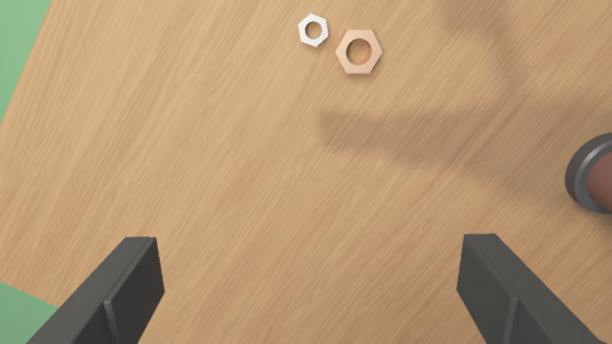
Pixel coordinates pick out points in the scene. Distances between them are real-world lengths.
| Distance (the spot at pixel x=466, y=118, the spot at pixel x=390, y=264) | 7.5in |
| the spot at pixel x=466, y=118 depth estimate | 16.6in |
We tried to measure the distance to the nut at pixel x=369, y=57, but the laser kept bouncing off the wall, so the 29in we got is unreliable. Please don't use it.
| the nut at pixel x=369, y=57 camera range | 15in |
